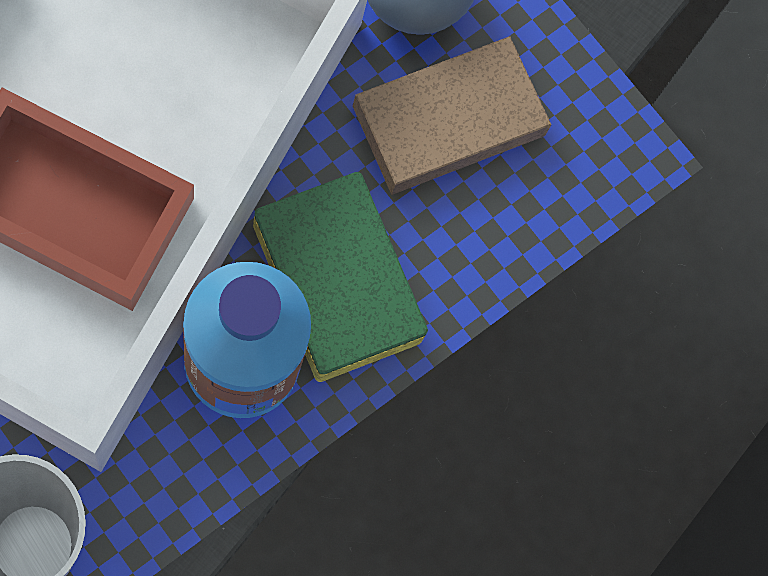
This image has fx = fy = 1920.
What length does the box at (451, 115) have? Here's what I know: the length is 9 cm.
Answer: 9 cm
